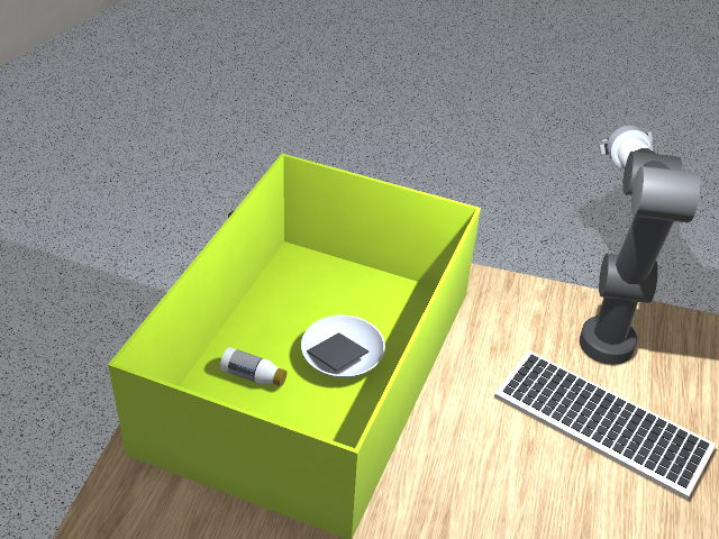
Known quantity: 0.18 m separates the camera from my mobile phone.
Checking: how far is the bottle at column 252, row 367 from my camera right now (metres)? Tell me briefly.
Maybe 1.64 m.
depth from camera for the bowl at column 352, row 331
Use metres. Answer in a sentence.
That's 1.75 m.
